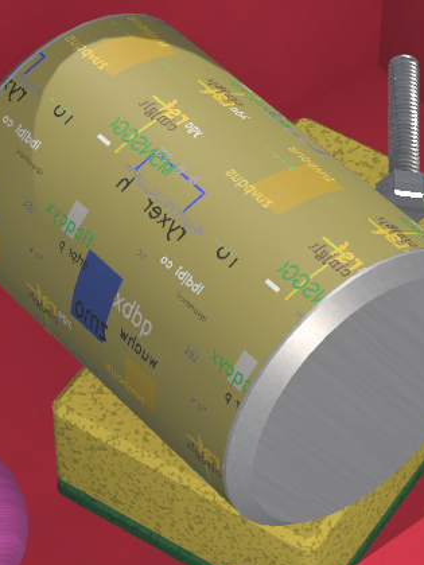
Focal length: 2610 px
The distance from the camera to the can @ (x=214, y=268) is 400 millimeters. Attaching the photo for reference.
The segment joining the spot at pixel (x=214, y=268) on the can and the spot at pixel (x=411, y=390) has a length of 41 millimeters.
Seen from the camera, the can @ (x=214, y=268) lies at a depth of 400 millimeters.
